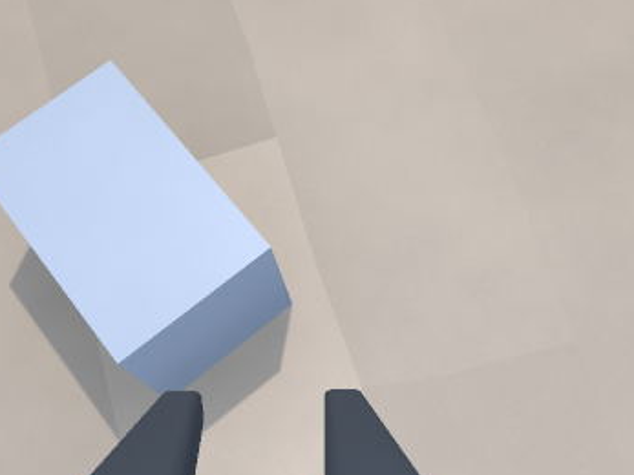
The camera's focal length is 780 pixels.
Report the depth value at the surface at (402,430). 180 mm
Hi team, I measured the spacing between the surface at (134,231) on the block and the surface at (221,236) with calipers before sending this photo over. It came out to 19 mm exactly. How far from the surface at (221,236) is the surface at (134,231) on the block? 19 mm
